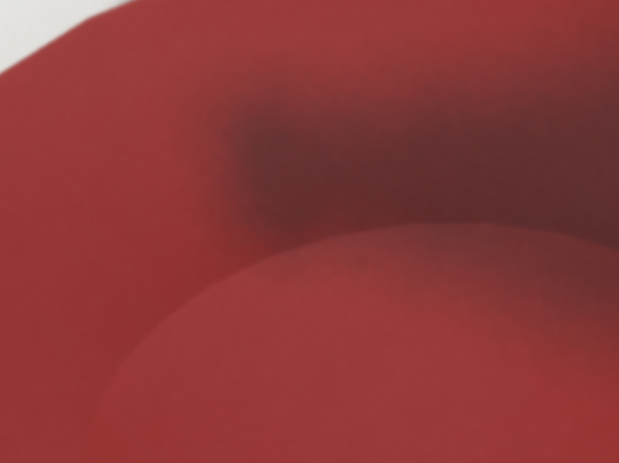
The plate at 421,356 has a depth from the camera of 188 millimeters.
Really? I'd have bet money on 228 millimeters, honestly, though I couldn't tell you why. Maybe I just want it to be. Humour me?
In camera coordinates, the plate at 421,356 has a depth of 188 millimeters.
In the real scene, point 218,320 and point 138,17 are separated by 67 millimeters, point to point.
